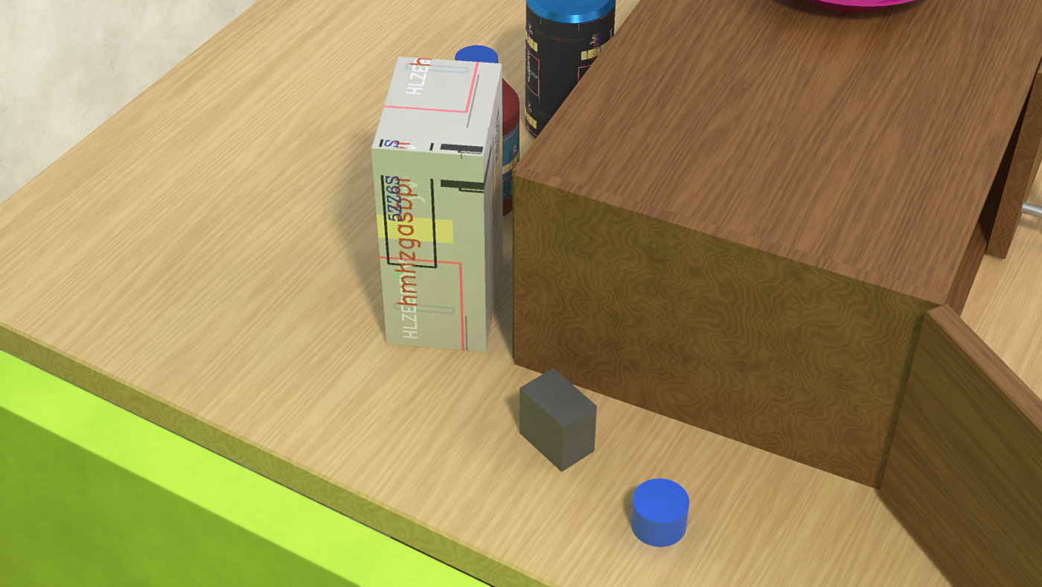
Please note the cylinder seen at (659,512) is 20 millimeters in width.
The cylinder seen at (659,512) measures 20 millimeters across.
